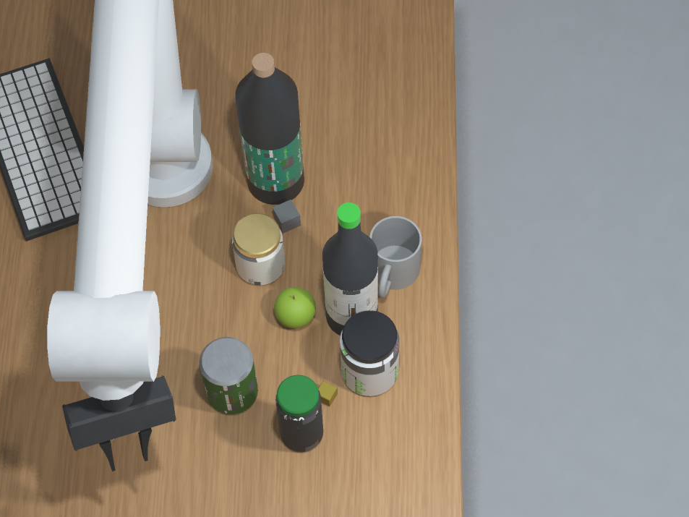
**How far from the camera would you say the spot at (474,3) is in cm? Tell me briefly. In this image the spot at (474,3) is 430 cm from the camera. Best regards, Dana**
Using the given value, 430 cm.

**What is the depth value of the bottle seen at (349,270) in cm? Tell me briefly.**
The depth is 257 cm.

